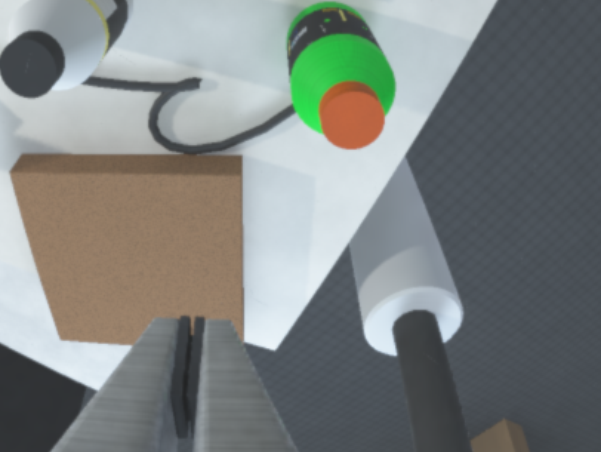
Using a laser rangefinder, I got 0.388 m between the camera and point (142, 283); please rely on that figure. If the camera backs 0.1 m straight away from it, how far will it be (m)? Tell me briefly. That would be 0.488 m.
